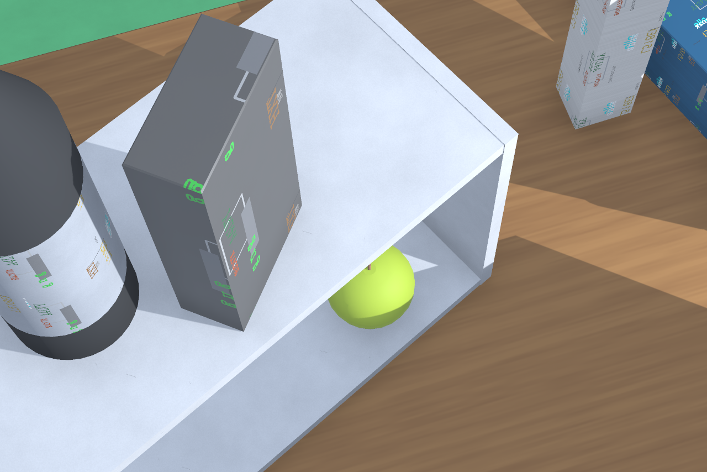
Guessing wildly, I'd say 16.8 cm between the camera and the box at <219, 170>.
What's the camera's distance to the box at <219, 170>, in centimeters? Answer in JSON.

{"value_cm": 58.5}

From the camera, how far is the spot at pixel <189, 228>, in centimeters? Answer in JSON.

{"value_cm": 61.9}

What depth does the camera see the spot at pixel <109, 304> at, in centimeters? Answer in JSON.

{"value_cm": 70.1}

